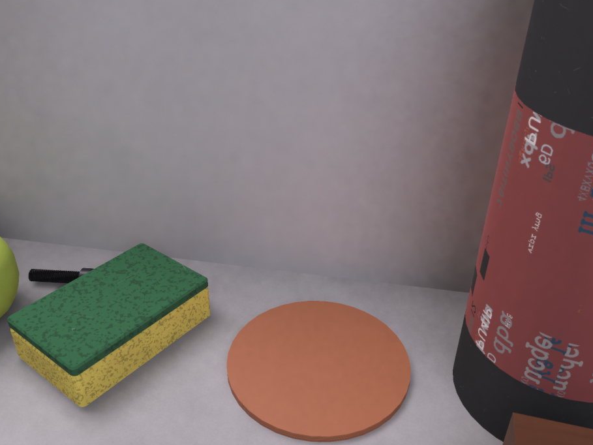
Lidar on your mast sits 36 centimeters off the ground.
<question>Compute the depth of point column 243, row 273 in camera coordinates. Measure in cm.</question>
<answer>It's 38.6 centimeters away.</answer>
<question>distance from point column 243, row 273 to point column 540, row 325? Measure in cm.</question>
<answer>Around 19.7 centimeters.</answer>
